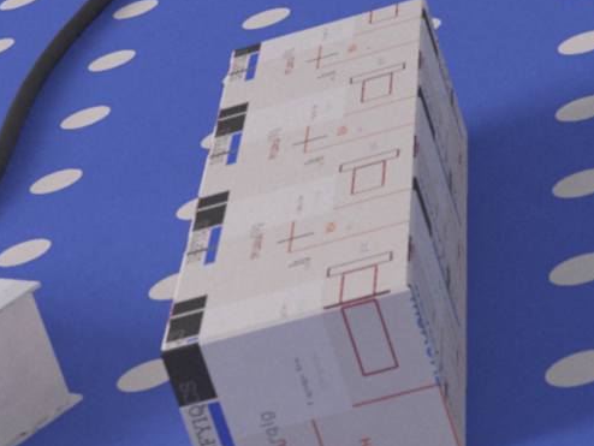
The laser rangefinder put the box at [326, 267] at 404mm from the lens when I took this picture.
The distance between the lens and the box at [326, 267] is 404mm.
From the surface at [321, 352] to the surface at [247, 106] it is 97mm.
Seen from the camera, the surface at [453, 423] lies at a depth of 396mm.
